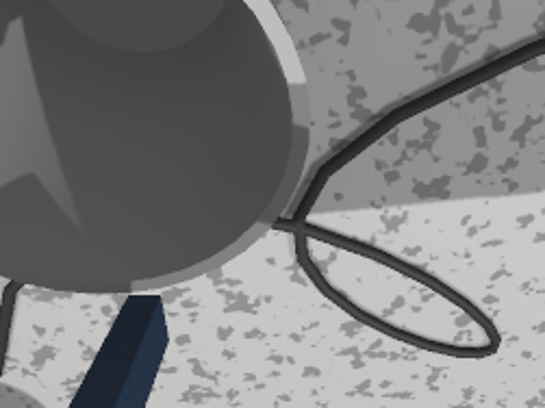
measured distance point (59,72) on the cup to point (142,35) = 2.5 centimeters
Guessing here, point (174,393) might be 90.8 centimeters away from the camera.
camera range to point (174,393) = 29.1 centimeters
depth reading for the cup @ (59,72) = 18.1 centimeters
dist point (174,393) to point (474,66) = 17.3 centimeters
